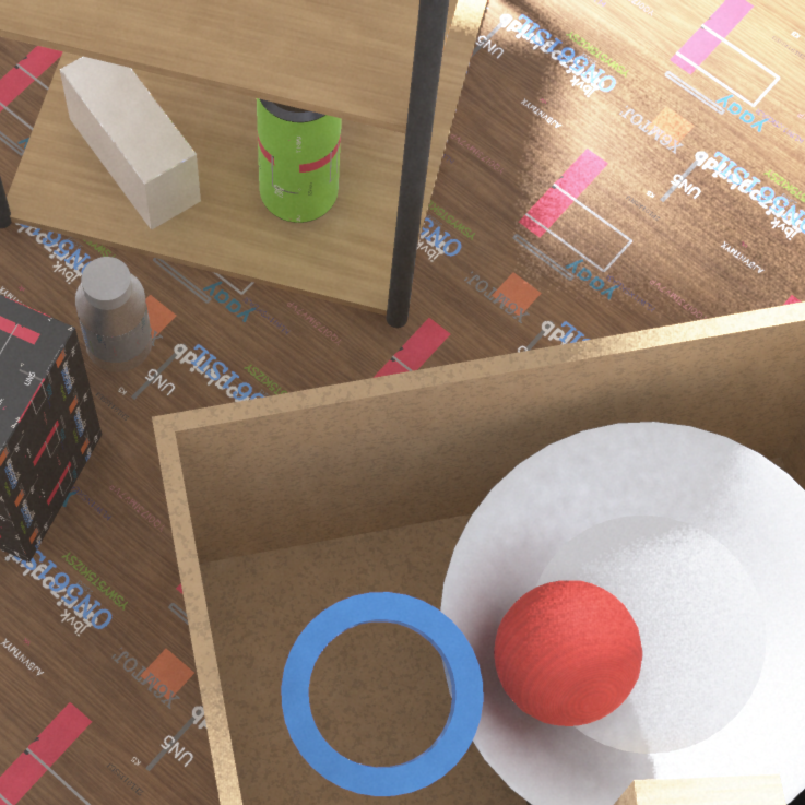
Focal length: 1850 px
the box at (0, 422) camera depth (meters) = 1.018
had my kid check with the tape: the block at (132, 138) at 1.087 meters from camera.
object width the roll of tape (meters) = 0.094
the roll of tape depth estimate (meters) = 0.87
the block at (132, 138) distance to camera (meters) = 1.087
